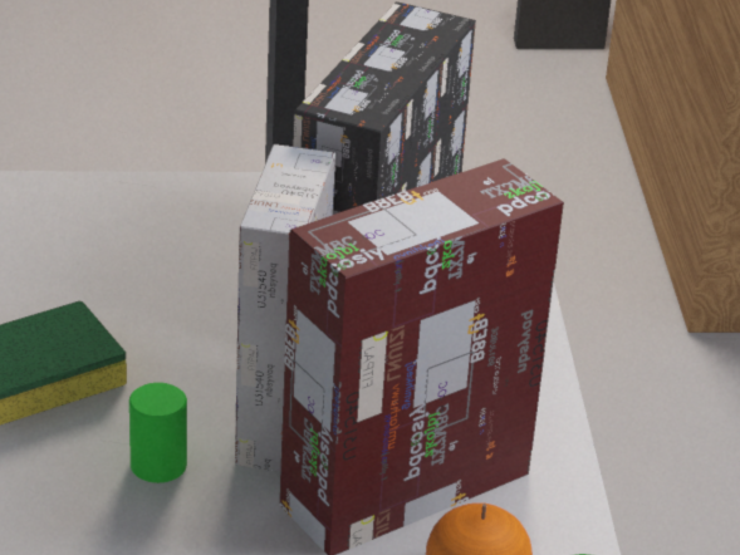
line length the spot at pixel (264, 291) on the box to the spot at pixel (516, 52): 2.33 metres
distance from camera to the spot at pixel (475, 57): 3.53 metres
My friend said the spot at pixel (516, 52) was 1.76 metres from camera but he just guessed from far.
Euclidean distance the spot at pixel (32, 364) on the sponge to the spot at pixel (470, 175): 0.33 metres
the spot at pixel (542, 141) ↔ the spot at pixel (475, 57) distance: 0.28 metres
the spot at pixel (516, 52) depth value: 3.55 metres
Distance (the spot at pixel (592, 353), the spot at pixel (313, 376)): 1.66 metres
